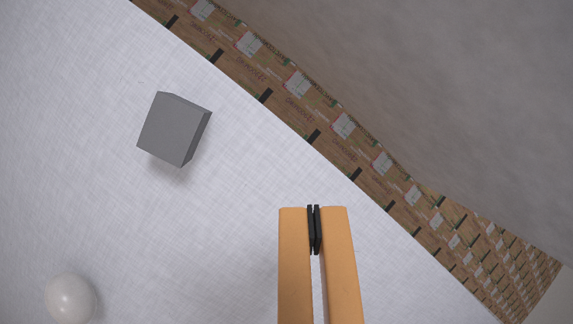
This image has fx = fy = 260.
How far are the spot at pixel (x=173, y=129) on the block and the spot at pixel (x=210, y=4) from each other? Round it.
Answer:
Measured in 3D, the distance from the spot at pixel (x=173, y=129) on the block to the spot at pixel (x=210, y=4) is 111 cm.
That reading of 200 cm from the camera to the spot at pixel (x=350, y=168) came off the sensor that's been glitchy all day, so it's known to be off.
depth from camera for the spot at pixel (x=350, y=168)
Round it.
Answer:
The camera depth at the spot at pixel (x=350, y=168) is 120 cm.
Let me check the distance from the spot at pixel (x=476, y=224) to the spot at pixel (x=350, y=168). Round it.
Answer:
Measured in 3D, the distance from the spot at pixel (x=476, y=224) to the spot at pixel (x=350, y=168) is 111 cm.
